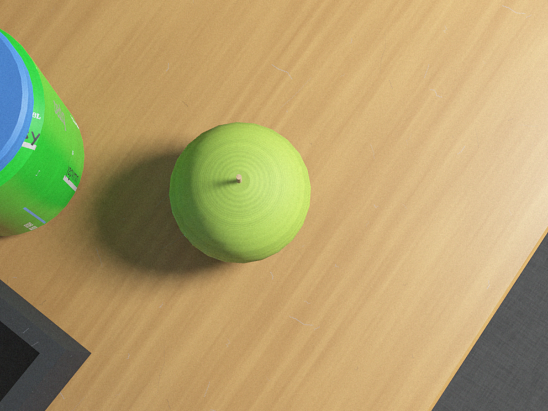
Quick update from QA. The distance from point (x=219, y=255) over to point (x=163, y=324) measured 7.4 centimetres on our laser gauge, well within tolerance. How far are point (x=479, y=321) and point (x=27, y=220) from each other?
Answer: 29.4 centimetres.
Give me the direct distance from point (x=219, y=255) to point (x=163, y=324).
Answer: 7.4 centimetres.
